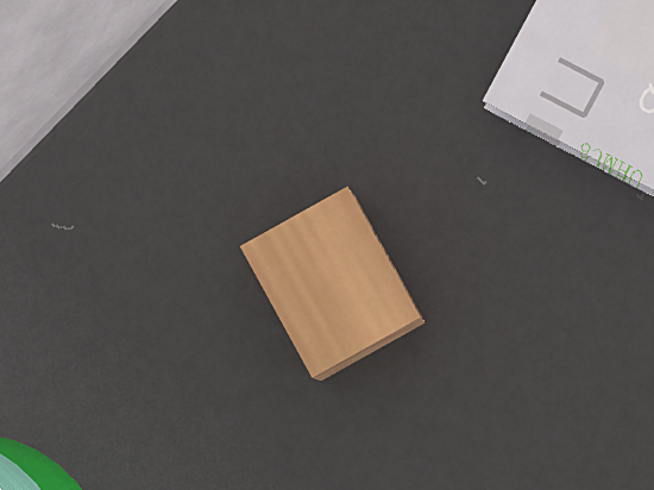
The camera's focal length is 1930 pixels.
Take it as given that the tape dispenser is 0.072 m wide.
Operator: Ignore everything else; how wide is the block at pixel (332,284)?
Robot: 0.031 m
